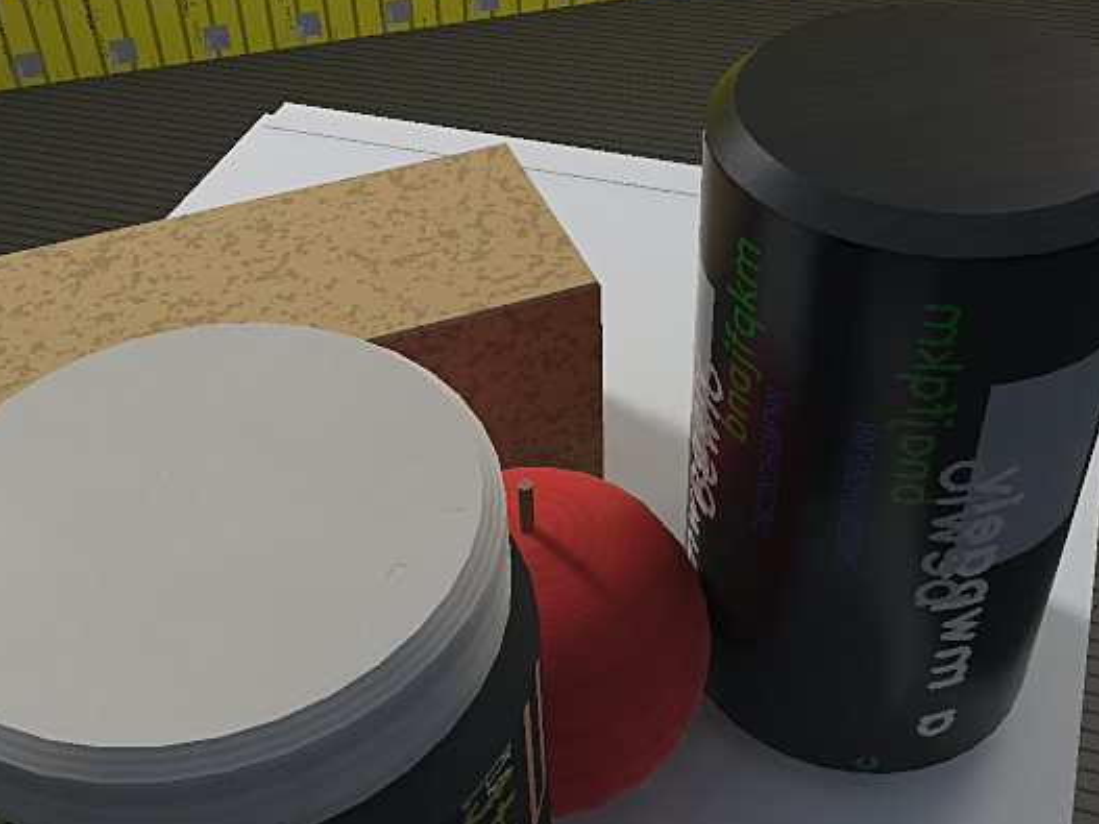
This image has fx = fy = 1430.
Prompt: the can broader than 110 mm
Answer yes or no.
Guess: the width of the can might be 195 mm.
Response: no

